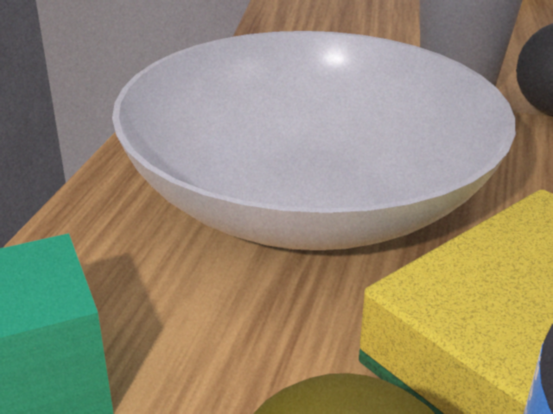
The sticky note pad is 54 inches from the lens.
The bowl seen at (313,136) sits 17.5 inches from the camera.
